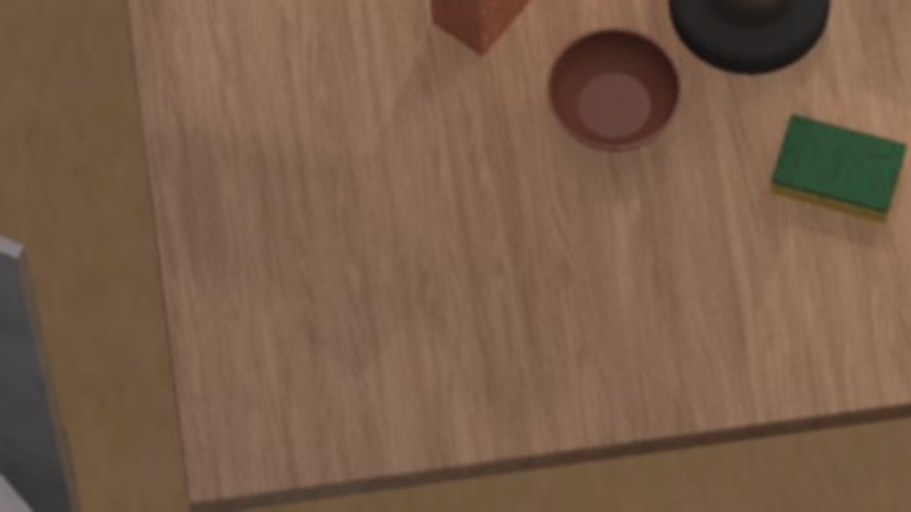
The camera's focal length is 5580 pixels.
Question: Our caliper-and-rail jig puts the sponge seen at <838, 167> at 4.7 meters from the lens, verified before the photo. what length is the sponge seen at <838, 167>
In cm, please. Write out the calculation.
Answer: Distance = 470.0 cm, as given
Endpoints: (780, 153), (896, 183)
Span in the image = sqrt((896 - 780)**2 + (183 - 153)**2) = 120 px
Actual span = distance * span in the image / focal length = 470.0 * 120 / 5580 = 10.1 cm
